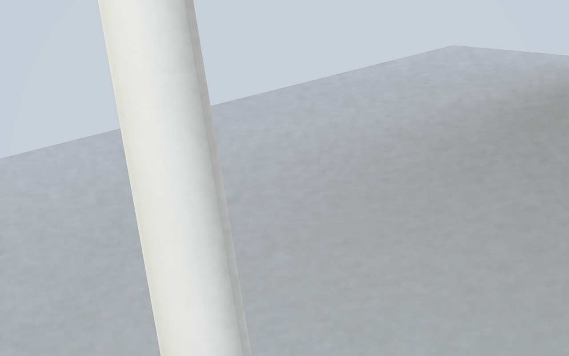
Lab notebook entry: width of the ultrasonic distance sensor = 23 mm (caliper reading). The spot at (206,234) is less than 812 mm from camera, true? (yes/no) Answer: Yes
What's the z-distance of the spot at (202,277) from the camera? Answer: 697 mm
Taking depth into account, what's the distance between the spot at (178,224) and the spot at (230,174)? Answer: 4581 mm
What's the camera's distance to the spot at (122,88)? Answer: 684 mm
